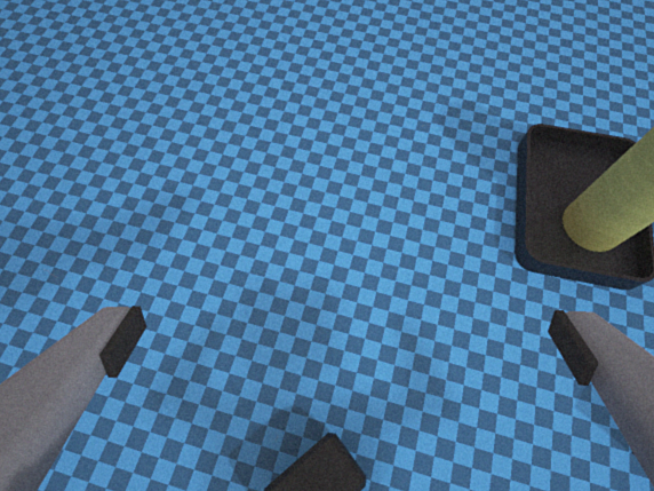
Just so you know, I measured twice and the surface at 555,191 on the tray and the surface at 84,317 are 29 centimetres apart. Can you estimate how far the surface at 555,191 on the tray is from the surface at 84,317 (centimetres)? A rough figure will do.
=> The 3D distance between the surface at 555,191 on the tray and the surface at 84,317 comes to 29 centimetres.
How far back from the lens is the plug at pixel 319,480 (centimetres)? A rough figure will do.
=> The distance between the lens and the plug at pixel 319,480 is 18 centimetres.
